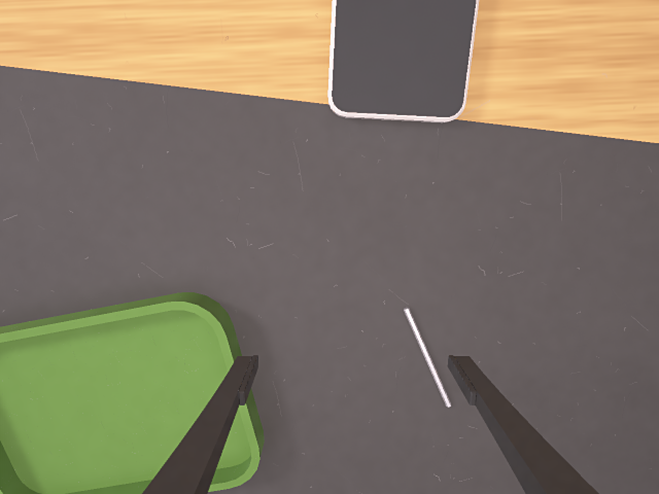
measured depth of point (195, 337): 9.1 inches
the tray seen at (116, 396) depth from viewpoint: 9.5 inches
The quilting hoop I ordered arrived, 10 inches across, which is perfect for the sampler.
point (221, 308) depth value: 9 inches
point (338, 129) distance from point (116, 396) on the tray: 9 inches
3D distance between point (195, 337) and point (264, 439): 3.6 inches
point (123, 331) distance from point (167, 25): 7.3 inches
